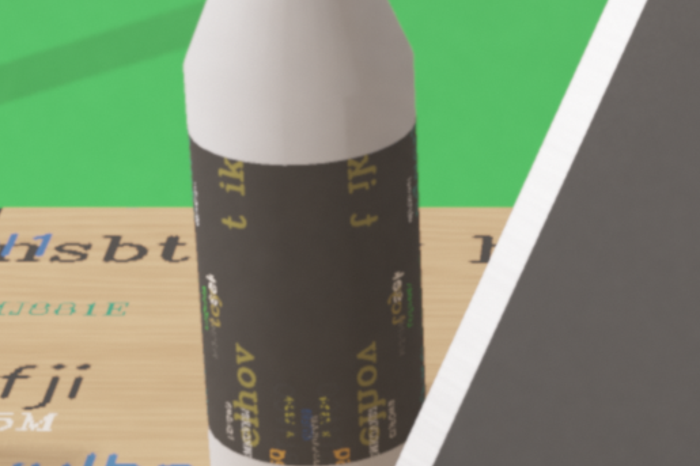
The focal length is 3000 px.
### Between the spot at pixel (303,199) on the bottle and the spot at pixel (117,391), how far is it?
From the spot at pixel (303,199) on the bottle to the spot at pixel (117,391) it is 11.8 centimeters.

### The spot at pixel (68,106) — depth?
Measured from the camera, the spot at pixel (68,106) is 260.3 centimeters away.

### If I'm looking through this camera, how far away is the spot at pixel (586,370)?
Along the camera's viewing axis, the spot at pixel (586,370) is 51.7 centimeters out.

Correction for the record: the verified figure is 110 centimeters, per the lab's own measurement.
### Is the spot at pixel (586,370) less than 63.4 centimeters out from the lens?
no

